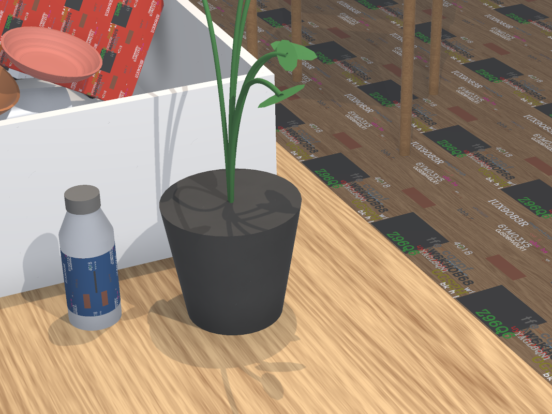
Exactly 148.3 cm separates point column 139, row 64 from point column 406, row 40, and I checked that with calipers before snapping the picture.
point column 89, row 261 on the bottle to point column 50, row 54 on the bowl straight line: 39.4 cm
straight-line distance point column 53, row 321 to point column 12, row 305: 5 cm
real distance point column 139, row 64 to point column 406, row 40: 148.3 cm
